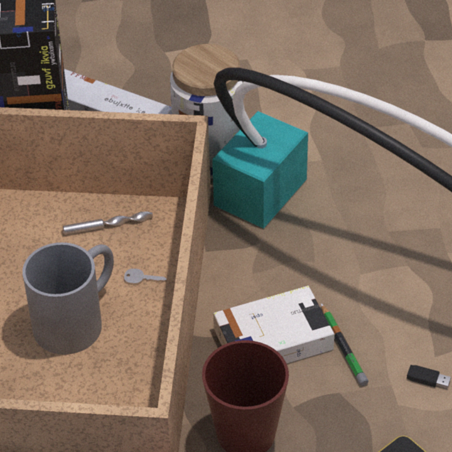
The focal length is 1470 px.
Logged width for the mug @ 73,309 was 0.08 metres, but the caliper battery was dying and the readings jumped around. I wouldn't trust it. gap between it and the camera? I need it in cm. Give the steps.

True size ≈ 7.4 cm
Endpoints: (26, 296), (98, 300)
Size in the image = √((98 − 26)² + (300 − 296)²) = 72 px
Distance = focal length × true size / size in the image = 1470 × 7.4 / 72 = 151.1 cm
